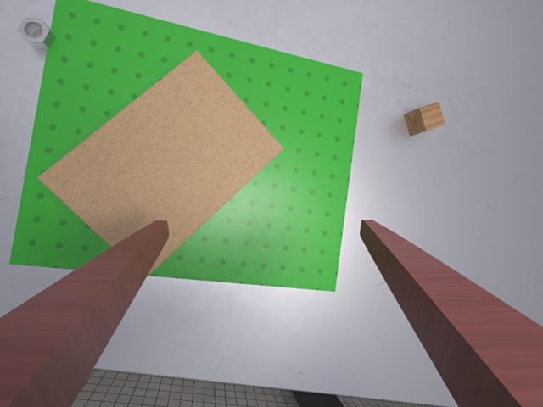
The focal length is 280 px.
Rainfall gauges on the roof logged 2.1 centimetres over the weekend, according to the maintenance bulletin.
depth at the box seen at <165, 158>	21.3 centimetres
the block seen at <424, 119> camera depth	28.4 centimetres
